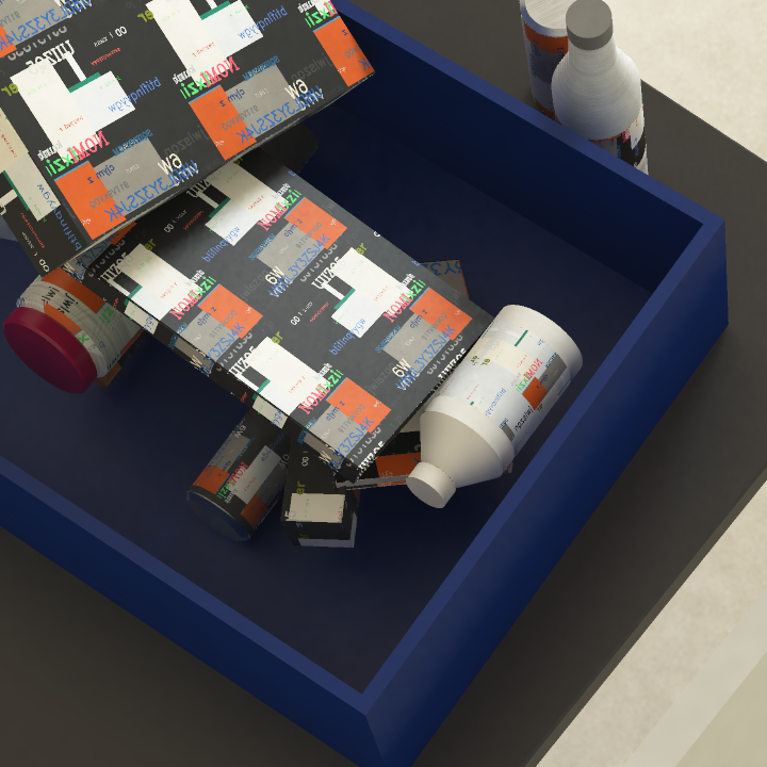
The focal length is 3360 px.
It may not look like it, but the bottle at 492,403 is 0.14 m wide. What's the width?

0.14 m

